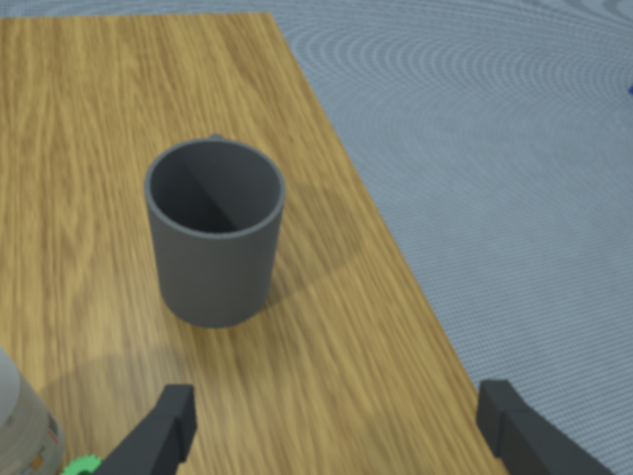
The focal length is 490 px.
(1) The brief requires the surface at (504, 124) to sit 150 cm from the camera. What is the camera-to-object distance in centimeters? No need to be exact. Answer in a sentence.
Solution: The distance between the lens and the surface at (504, 124) is 208 cm.
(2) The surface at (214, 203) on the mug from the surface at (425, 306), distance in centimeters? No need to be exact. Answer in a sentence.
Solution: A straight line from the surface at (214, 203) on the mug to the surface at (425, 306) would be 18 cm long.
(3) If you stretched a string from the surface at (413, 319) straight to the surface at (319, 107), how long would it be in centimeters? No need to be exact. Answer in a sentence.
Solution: The surface at (413, 319) and the surface at (319, 107) are 25 cm apart.
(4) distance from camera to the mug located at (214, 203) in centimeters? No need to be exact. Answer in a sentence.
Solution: The camera is separated from the mug located at (214, 203) by 35 cm.
